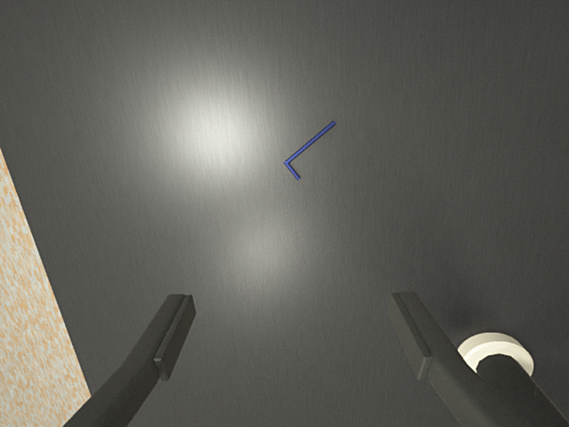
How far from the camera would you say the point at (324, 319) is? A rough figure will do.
Around 0.4 metres.
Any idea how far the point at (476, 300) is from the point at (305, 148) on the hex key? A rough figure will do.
Around 0.32 metres.
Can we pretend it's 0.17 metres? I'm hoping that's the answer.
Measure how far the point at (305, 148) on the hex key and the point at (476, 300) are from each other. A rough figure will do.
Around 0.32 metres.
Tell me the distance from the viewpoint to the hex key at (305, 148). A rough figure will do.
Around 0.33 metres.
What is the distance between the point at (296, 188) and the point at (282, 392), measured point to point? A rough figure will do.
Around 0.37 metres.
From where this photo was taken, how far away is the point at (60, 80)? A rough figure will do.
Around 0.36 metres.
